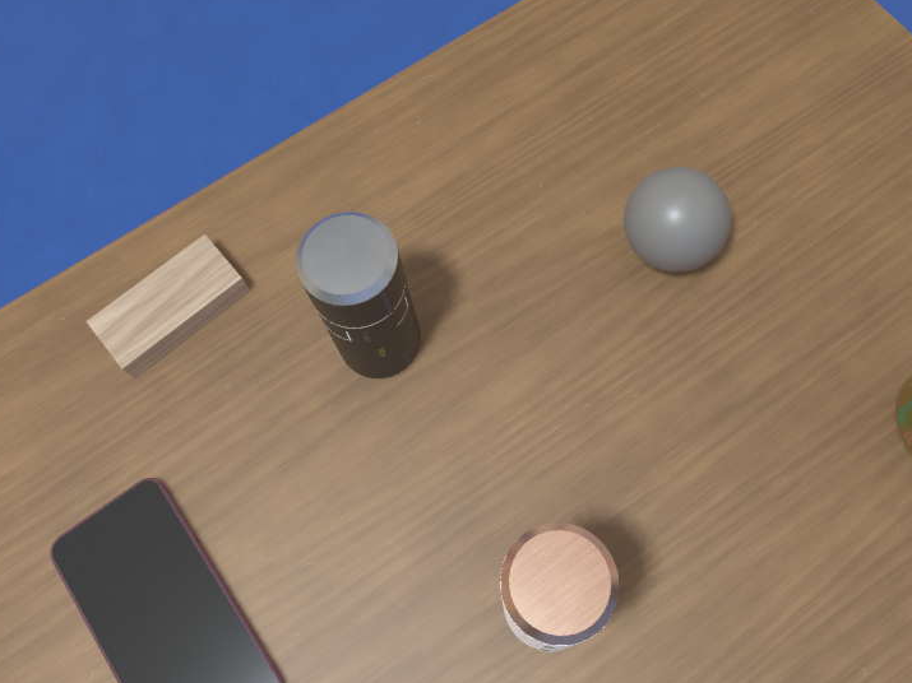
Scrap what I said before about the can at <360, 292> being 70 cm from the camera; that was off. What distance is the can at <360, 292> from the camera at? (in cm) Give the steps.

Real size ≈ 5.0 cm
Edges: (320, 316), (403, 274)
Size in the image = √((403 - 320)² + (316 - 274)²) = 93 px
Focal length ≈ 910 px
Distance = focal length × real size / size in the image = 910 × 5.0 / 93 = 48.9 cm
